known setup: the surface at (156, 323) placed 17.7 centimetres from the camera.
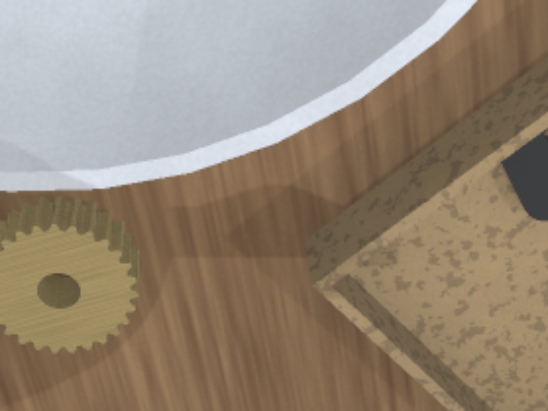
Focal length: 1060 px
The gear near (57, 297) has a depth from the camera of 16.6 centimetres.
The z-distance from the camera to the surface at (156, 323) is 17.7 centimetres.
